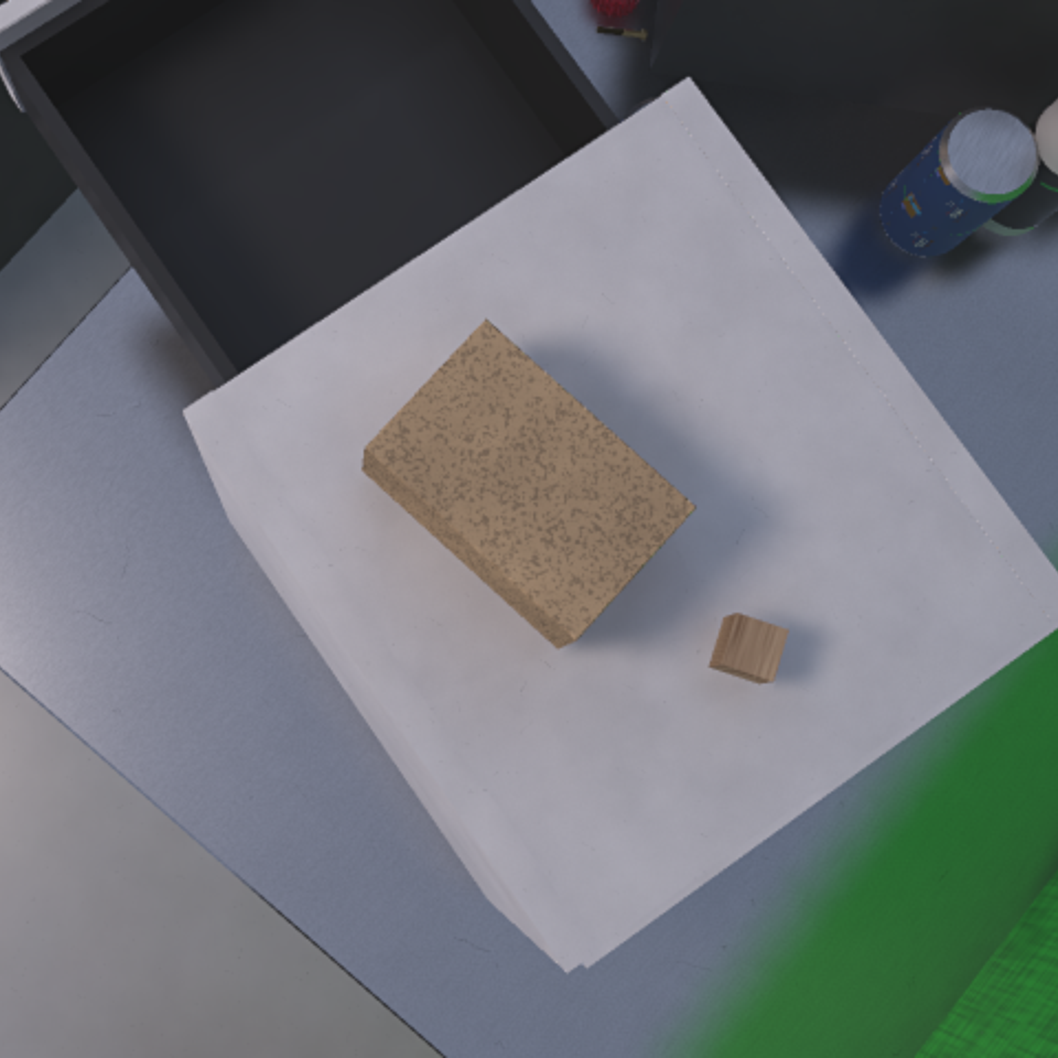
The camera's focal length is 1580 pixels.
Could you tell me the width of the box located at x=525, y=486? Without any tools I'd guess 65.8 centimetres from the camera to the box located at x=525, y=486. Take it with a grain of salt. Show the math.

Distance from the camera ≈ 70.4 cm
Edges: (459, 557), (588, 413)
Apparent size = √((588 - 459)² + (557 - 413)²) = 193 px
True size = distance from the camera × apparent size / focal length = 70.4 × 193 / 1580 = 8.6 cm
